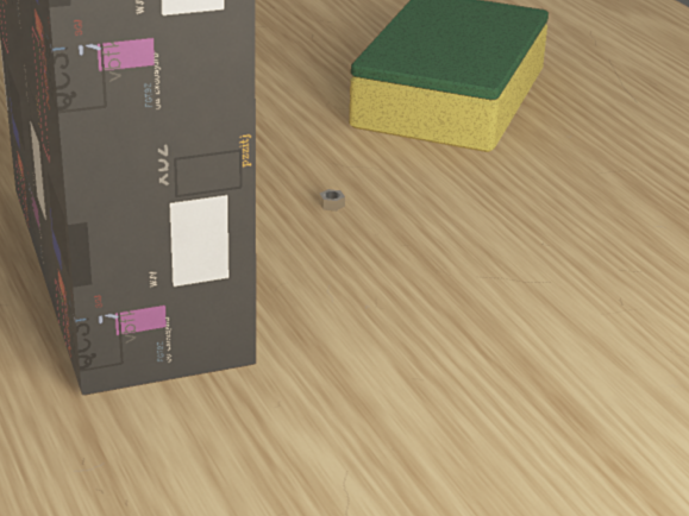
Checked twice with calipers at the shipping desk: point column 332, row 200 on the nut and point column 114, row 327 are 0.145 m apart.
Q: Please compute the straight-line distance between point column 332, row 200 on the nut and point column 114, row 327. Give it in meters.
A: 0.145 m
